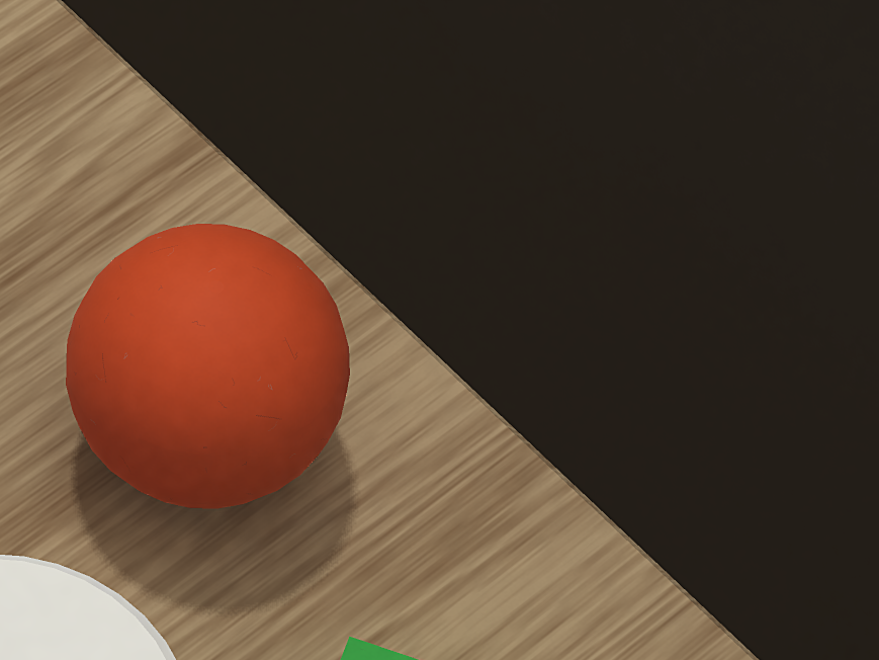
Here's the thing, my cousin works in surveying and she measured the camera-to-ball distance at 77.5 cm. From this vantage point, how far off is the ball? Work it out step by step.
Depth = 77.5 cm (as stated)
So the depth is 77.5 cm.
